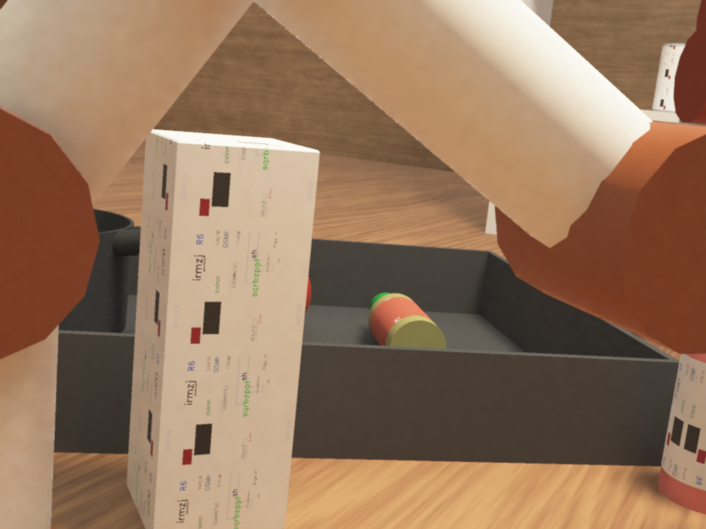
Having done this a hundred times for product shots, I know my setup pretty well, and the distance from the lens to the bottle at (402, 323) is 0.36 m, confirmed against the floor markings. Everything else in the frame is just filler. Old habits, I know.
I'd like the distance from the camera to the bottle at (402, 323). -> 0.36 m.
